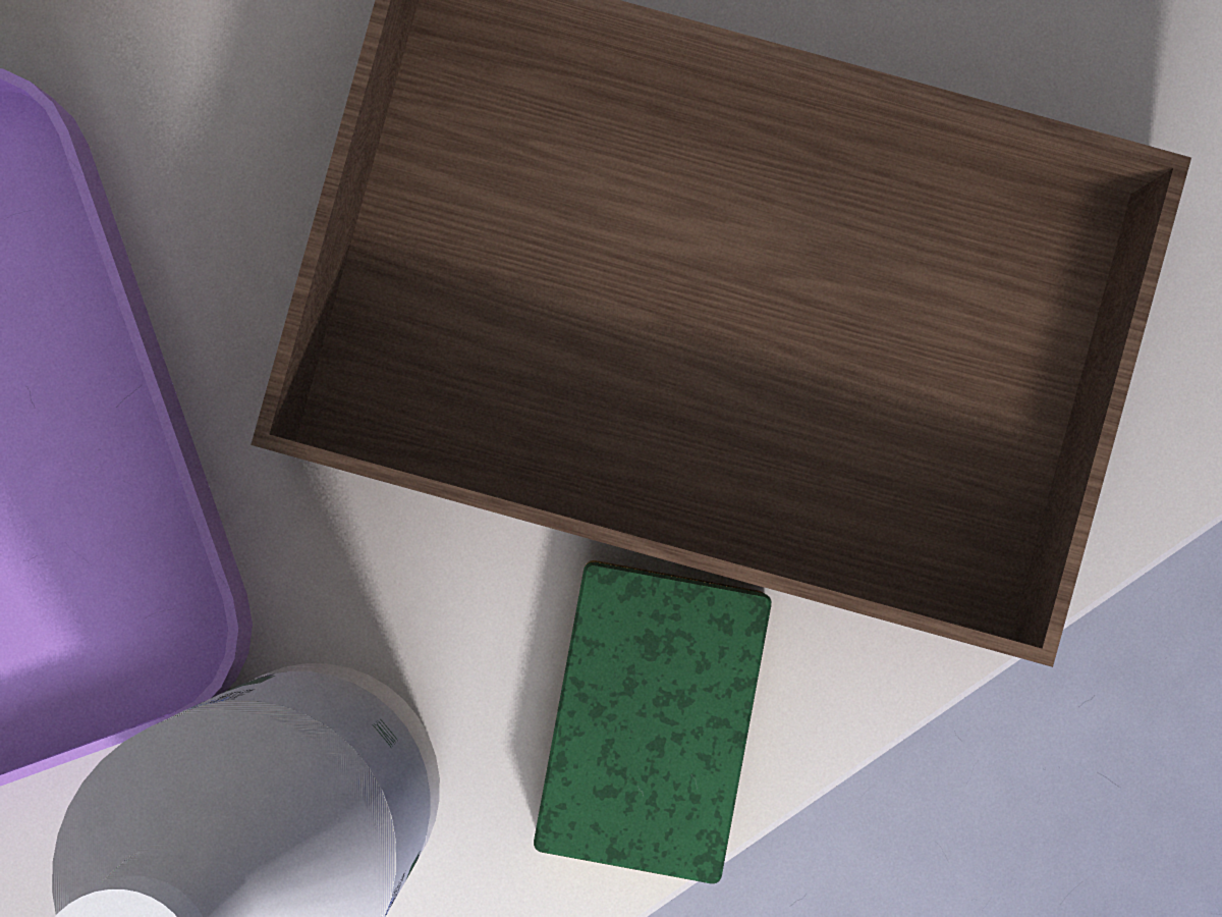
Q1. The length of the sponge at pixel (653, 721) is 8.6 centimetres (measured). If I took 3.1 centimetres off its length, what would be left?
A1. 5.5 centimetres.

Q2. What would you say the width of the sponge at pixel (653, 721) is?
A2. Approximately 5.6 centimetres.

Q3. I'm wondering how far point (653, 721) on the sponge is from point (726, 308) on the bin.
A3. Approximately 12.8 centimetres.

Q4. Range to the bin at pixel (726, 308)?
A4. Approximately 75 centimetres.

